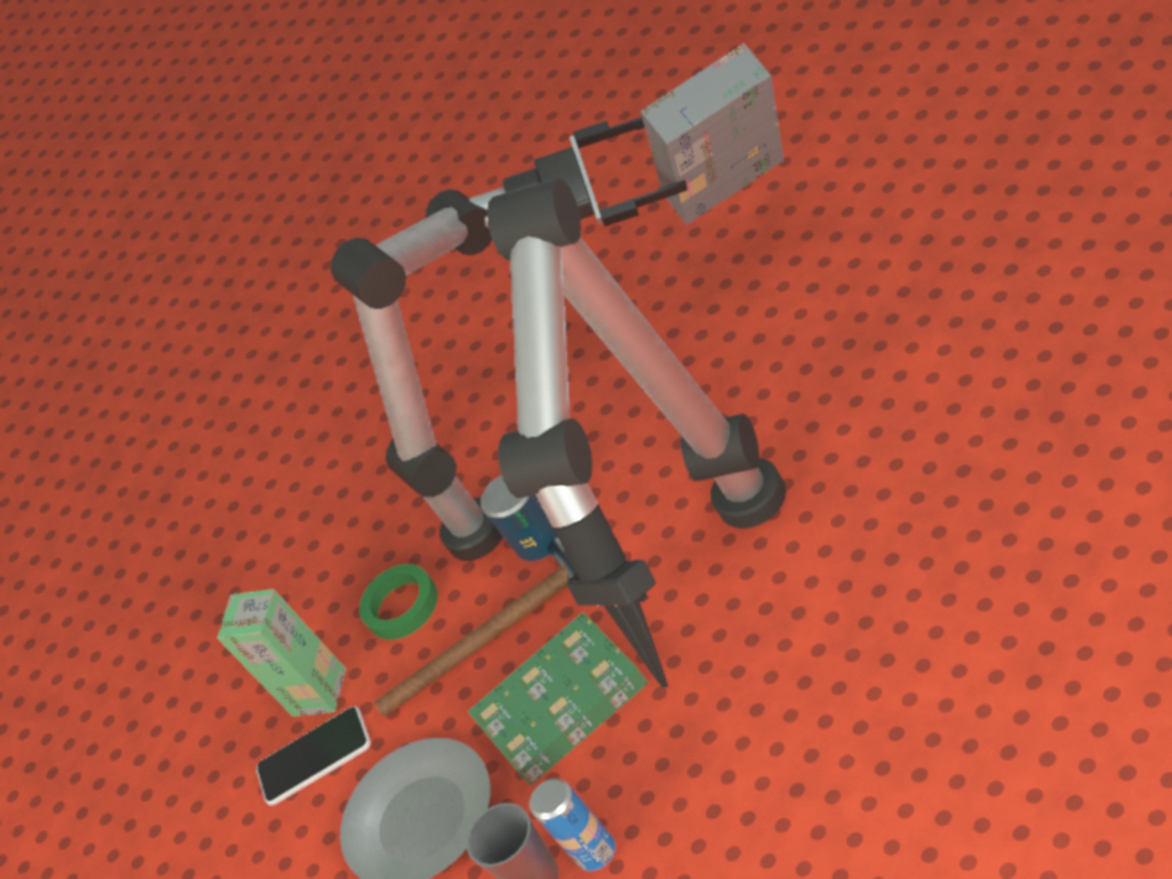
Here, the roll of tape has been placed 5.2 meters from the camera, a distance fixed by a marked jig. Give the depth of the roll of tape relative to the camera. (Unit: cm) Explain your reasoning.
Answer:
Depth = 520.0 cm (your figure)
There's nothing to calculate: the depth is 520.0 cm.
